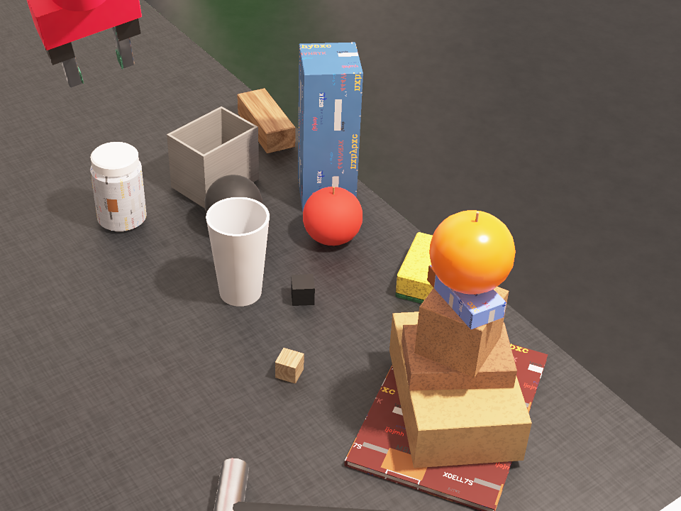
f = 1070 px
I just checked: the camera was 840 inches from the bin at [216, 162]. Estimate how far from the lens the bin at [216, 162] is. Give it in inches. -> 840 inches can't be right. It looks like about 52.6 inches.
